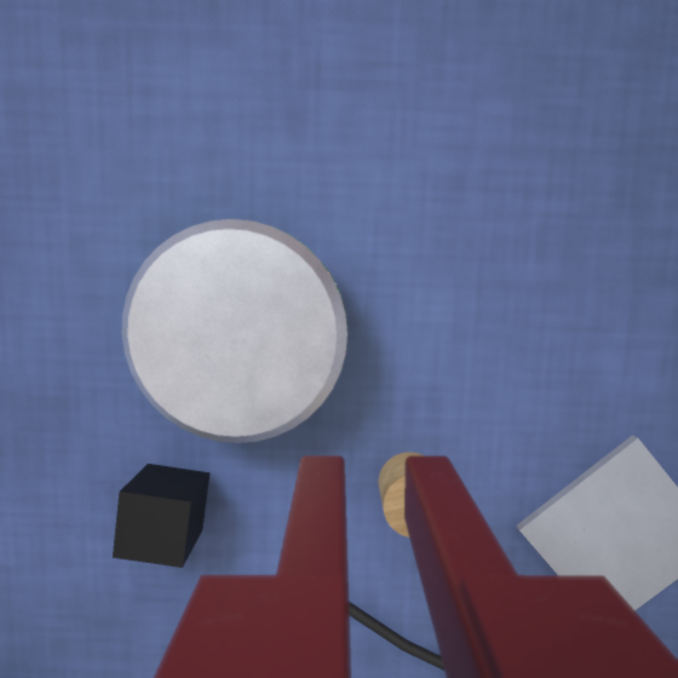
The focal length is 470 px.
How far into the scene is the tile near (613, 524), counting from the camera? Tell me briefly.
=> 21.6 centimeters from the camera.
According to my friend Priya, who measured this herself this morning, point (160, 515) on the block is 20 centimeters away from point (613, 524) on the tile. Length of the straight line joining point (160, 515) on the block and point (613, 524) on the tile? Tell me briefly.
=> 20 centimeters
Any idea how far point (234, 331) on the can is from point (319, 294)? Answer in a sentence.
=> It comes to 3.4 centimeters.
